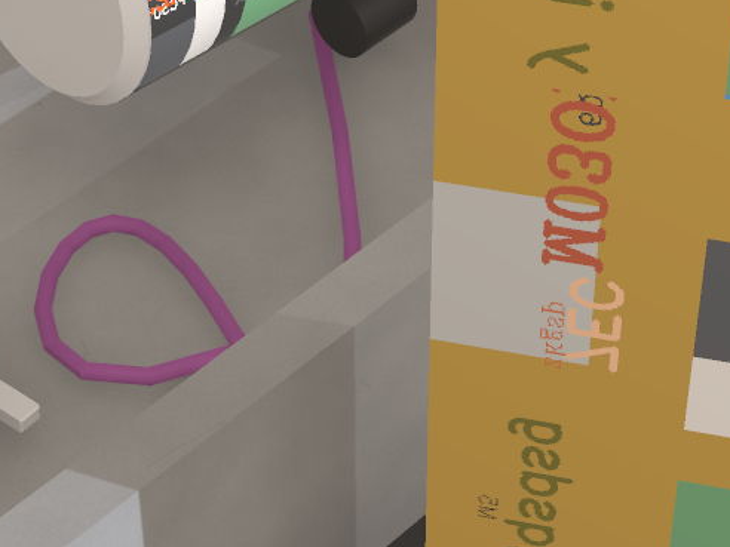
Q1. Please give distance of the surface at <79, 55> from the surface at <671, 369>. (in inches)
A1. About 9.4 inches.

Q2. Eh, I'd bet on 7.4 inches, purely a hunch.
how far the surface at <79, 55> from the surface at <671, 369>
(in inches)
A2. I'd say 9.4 inches.

